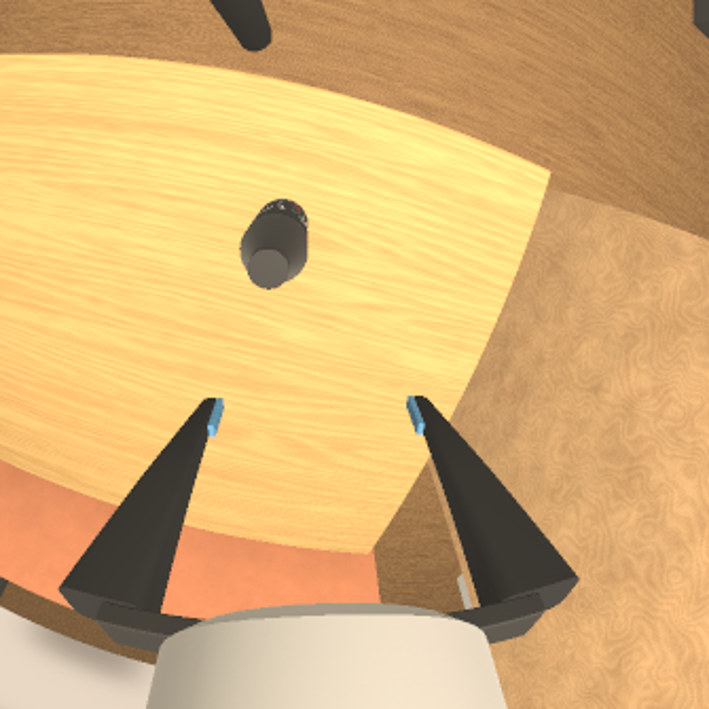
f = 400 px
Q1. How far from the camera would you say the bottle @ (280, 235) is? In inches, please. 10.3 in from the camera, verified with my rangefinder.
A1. 10.3

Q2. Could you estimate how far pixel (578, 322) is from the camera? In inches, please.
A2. 22

